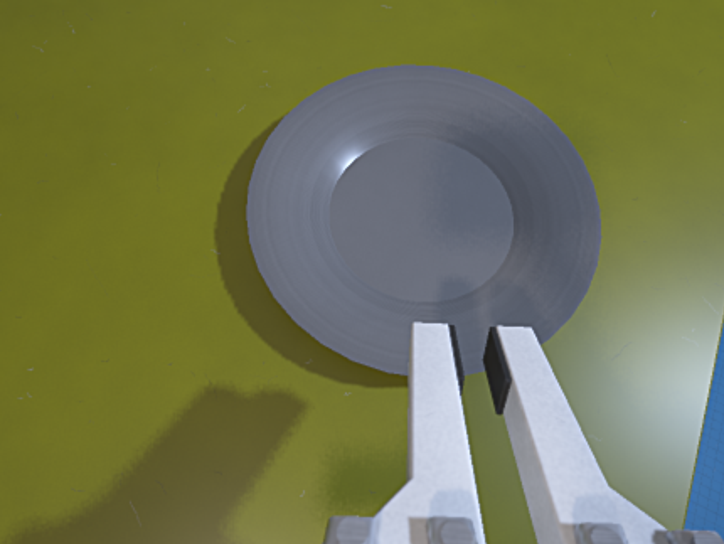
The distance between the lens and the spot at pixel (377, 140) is 207 millimetres.
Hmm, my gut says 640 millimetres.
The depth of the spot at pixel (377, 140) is 207 millimetres.
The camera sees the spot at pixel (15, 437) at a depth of 163 millimetres.
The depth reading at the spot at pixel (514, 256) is 185 millimetres.
